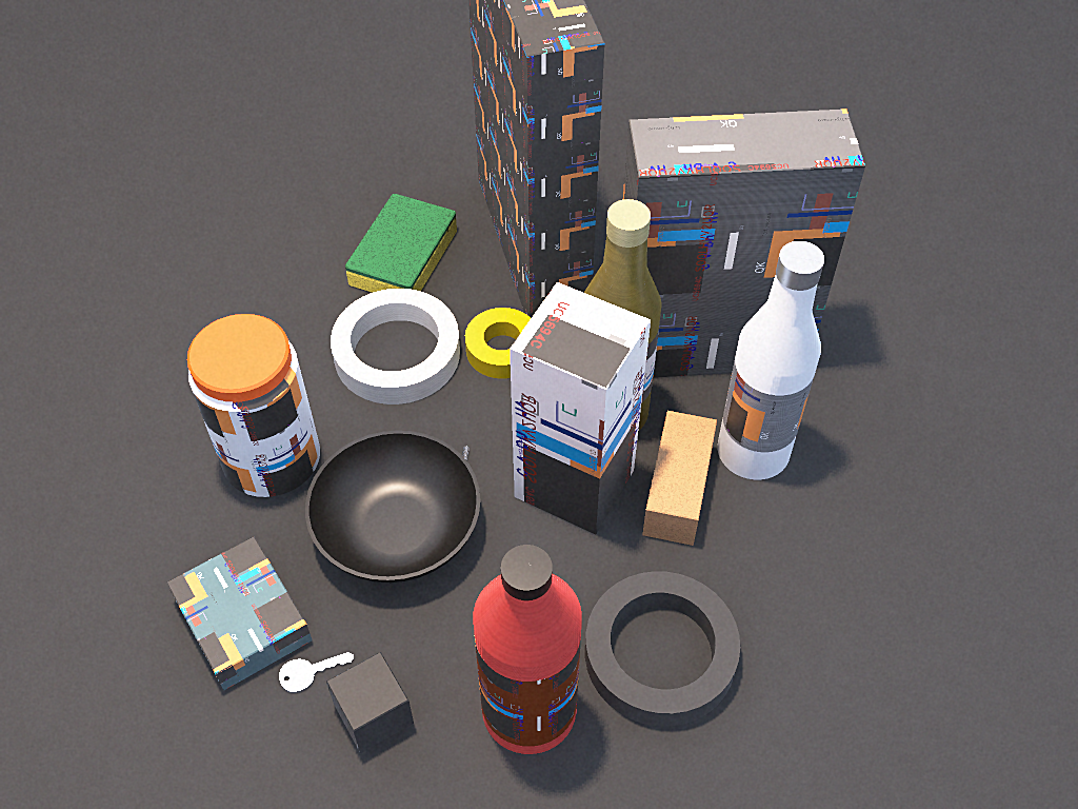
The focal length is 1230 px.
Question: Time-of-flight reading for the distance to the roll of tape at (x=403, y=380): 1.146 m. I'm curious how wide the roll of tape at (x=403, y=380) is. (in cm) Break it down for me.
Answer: Distance from the camera = 114.6 cm (from the question)
Edge pixels: (333, 355), (458, 337)
Apparent size = sqrt((458 - 333)^2 + (355 - 337)^2) = 126 px
True size = distance from the camera * apparent size / focal length = 114.6 * 126 / 1230 = 11.7 cm
